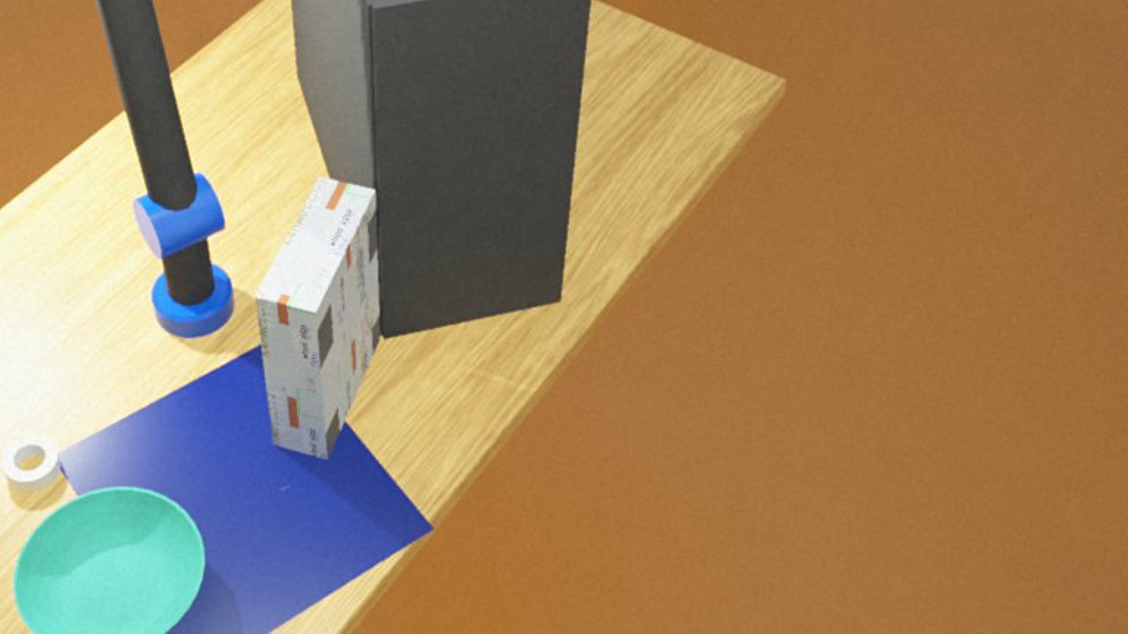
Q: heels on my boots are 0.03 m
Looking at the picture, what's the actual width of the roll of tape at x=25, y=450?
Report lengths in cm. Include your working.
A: Depth ≈ 144.5 cm
Edges: (4, 472), (57, 454)
Apparent span = sqrt((57 - 4)^2 + (472 - 454)^2) = 56 px
Focal length ≈ 1490 px
Physical span = depth * apparent span / focal length = 144.5 * 56 / 1490 = 5.4 cm
